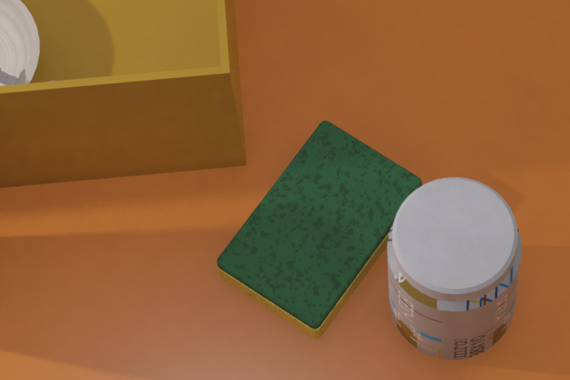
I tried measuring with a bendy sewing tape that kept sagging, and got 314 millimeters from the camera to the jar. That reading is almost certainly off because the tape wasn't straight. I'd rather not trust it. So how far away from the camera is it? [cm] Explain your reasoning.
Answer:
Physical size ≈ 6.6 cm
Edges: (388, 268), (519, 268)
Apparent size = 519 - 388 = 131 px
Focal length ≈ 2190 px
Depth = focal length · physical size / apparent size = 2190 · 6.6 / 131 = 110.3 cm
